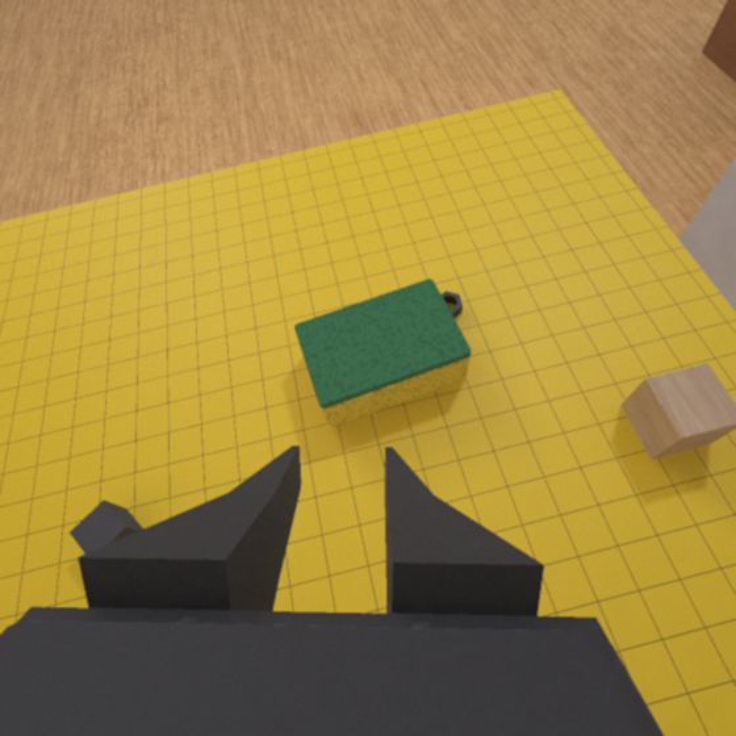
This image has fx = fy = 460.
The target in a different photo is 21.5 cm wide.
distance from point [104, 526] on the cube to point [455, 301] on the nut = 28.3 cm
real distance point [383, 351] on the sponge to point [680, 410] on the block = 17.8 cm
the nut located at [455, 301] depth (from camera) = 35.7 cm
